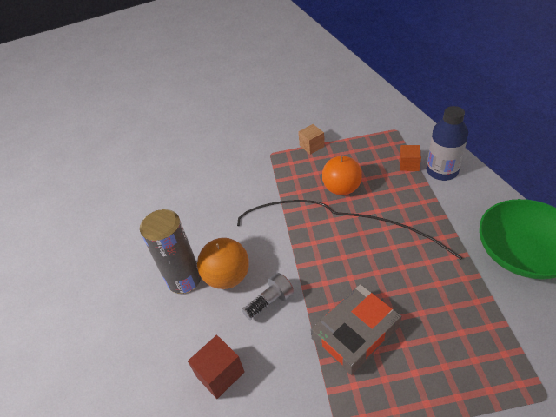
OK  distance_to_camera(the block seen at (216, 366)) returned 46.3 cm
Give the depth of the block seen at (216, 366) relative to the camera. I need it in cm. 46.3 cm
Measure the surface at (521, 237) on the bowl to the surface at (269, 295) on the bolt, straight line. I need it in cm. ~31.7 cm
